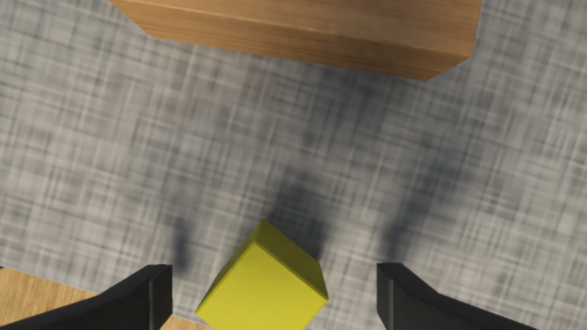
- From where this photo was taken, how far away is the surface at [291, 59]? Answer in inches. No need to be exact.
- Depth: 5in.
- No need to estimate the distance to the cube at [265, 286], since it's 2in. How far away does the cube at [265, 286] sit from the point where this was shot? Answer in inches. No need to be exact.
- 2in from the camera.
